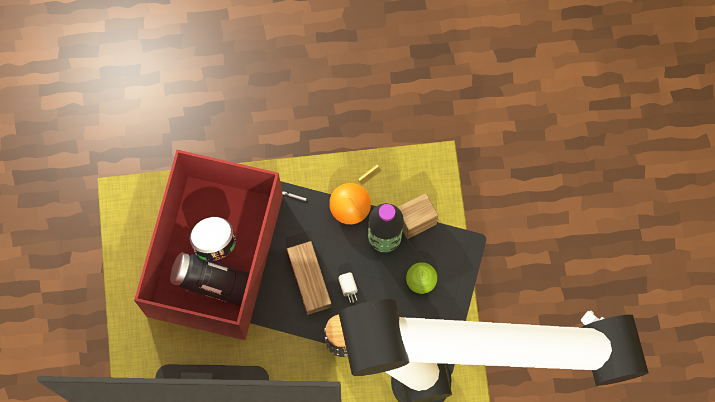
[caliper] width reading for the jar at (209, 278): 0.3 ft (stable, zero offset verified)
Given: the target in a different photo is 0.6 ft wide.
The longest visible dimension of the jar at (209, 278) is 0.6 ft.
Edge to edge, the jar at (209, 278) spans 0.3 ft.
